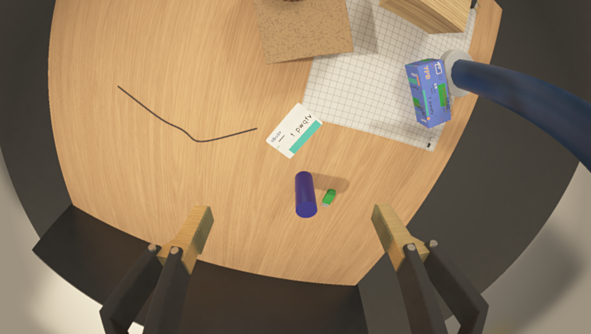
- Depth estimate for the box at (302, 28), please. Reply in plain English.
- The box at (302, 28) is at a depth of 8.2 inches.
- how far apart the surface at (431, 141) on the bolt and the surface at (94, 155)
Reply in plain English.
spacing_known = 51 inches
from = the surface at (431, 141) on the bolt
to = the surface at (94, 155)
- The vector from the surface at (431, 141) on the bolt to the surface at (94, 155) has a length of 51 inches.
